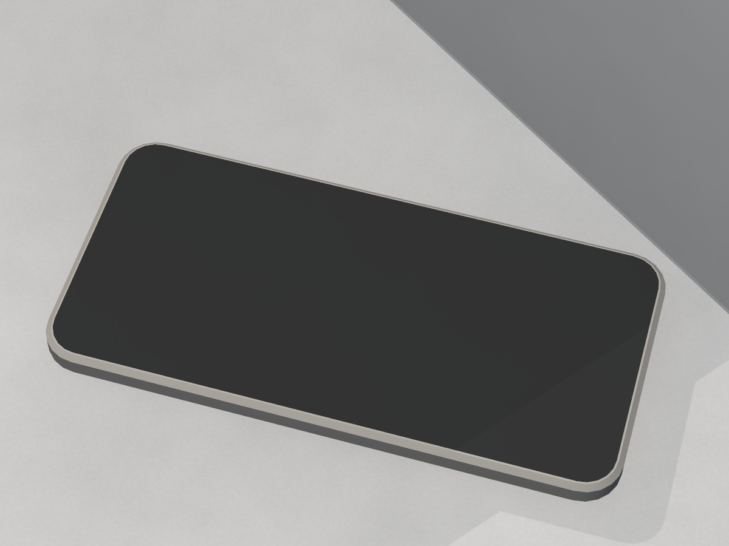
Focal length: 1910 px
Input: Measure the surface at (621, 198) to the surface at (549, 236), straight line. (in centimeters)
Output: 55.4 cm.
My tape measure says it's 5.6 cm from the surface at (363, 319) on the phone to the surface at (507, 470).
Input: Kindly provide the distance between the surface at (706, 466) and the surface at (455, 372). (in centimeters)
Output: 6.7 cm.
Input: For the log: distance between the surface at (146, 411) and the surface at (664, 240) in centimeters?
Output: 59.6 cm.
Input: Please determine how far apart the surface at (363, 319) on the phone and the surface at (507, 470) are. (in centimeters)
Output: 5.6 cm.
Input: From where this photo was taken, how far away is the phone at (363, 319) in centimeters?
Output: 49.3 cm.
